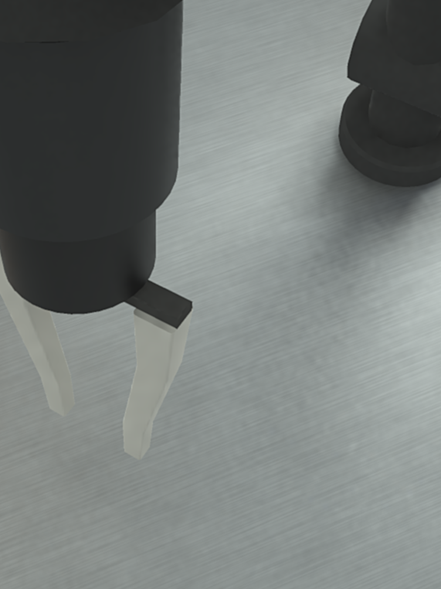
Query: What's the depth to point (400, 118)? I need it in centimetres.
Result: It's 76.7 centimeters away.
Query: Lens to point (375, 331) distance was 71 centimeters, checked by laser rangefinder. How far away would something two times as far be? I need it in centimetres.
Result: It works out to 142 centimeters.
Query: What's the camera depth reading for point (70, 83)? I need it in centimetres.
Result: The camera is 17.5 centimeters from point (70, 83).
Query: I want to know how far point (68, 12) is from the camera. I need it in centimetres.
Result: Depth: 15.6 centimeters.
